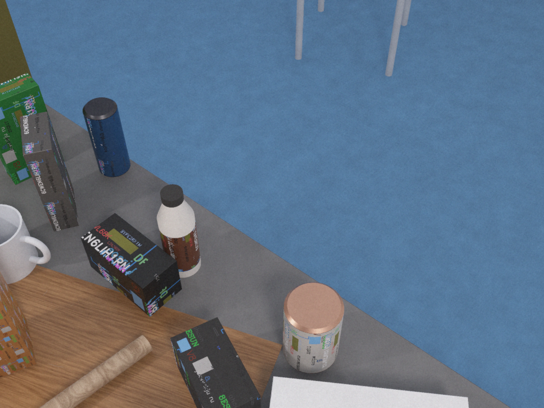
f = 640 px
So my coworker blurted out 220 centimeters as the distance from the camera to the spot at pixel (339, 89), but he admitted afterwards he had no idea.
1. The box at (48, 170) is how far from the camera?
roughly 90.5 centimeters
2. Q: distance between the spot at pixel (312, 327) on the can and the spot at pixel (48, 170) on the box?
roughly 43.8 centimeters
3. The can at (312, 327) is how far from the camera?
roughly 75.8 centimeters
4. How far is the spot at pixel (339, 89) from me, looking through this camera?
roughly 252.1 centimeters
